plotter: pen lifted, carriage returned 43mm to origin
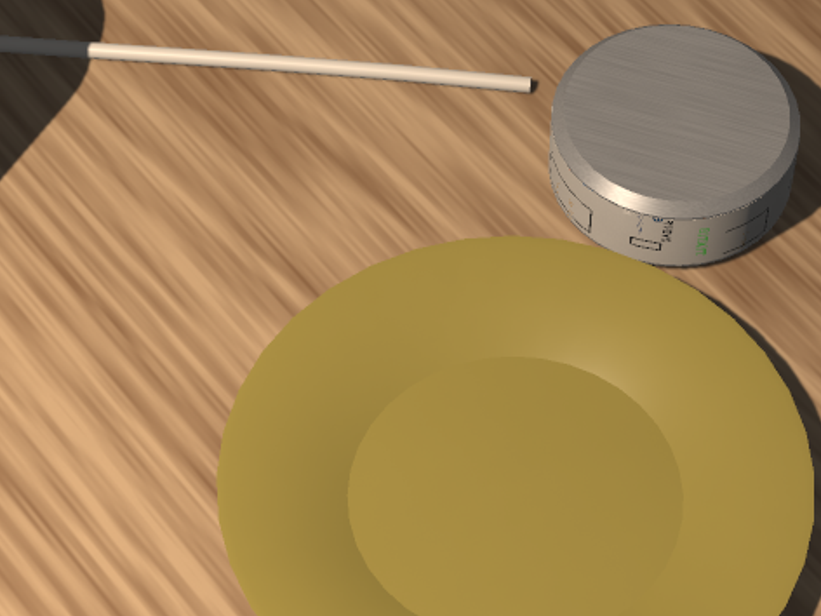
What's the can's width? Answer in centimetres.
8.4 centimetres
